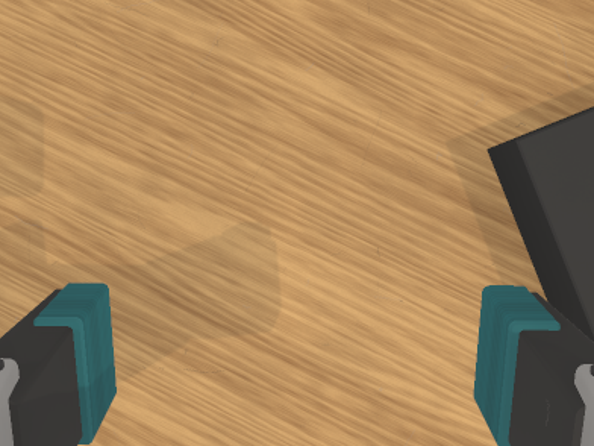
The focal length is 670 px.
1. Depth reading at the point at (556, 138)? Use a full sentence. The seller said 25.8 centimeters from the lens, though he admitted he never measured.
Seen from the camera, the point at (556, 138) lies at a depth of 23.2 centimeters.
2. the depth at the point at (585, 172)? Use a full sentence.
The point at (585, 172) sits 23.2 centimeters from the camera.
